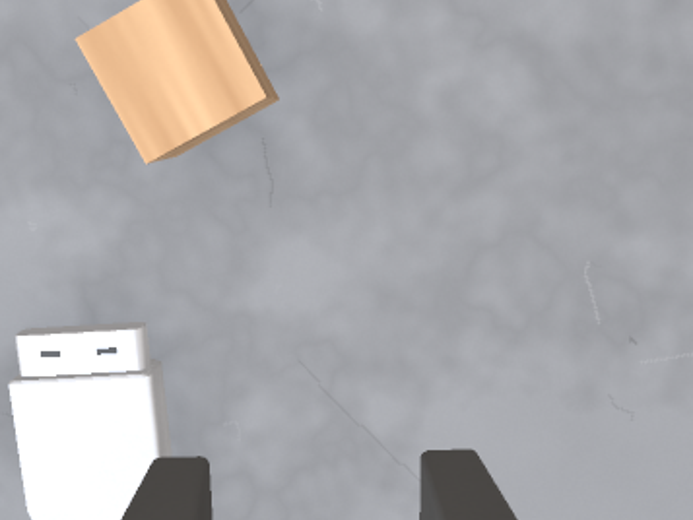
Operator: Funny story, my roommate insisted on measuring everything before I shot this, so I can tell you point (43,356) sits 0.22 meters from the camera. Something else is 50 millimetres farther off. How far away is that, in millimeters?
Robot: That comes to 270 millimetres.
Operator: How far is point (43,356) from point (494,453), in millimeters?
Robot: I get 140 millimetres.
